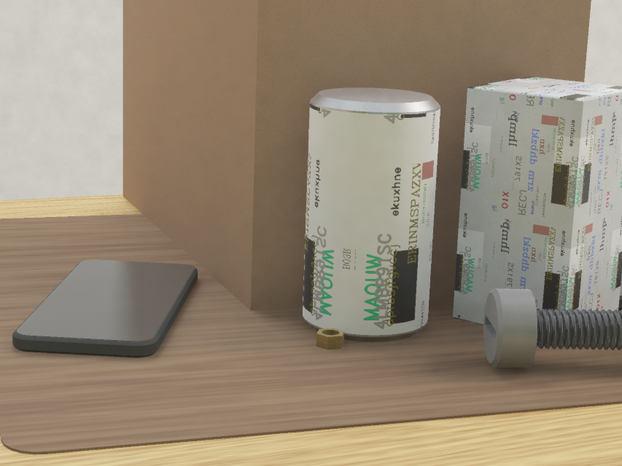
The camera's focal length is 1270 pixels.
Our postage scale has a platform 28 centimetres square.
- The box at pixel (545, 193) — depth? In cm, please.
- Approximately 64 centimetres.
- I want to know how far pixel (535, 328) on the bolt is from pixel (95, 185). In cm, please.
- roughly 356 centimetres
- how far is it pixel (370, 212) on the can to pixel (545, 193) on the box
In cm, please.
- Looks like 9 centimetres.
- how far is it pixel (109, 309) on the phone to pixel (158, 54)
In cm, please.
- Approximately 24 centimetres.
